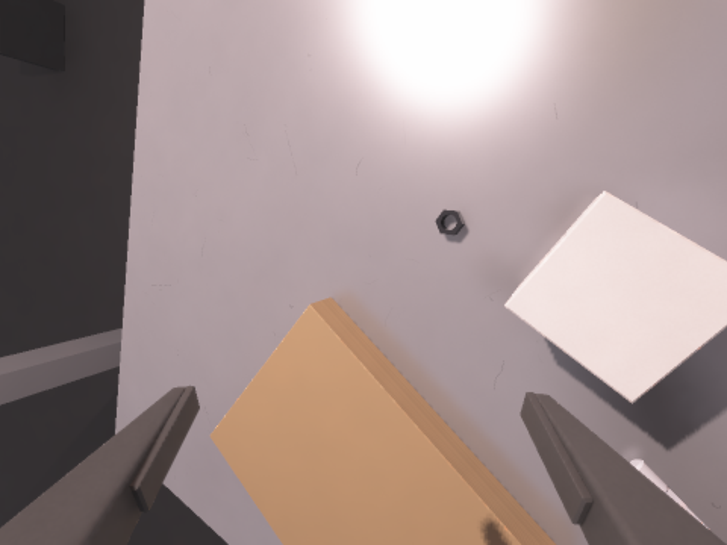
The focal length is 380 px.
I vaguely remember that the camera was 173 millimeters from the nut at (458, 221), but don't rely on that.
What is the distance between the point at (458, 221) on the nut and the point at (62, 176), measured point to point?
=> Approximately 2663 millimeters
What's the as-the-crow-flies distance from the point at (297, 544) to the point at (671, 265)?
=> Approximately 277 millimeters
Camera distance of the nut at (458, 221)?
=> Approximately 201 millimeters
